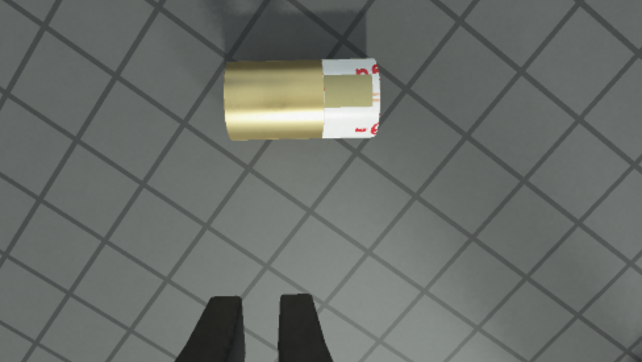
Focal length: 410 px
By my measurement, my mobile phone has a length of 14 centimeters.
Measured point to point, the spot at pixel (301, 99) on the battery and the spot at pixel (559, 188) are 14 centimeters apart.
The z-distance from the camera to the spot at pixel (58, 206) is 20 centimeters.
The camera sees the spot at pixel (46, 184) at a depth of 19 centimeters.
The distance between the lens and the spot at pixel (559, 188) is 21 centimeters.
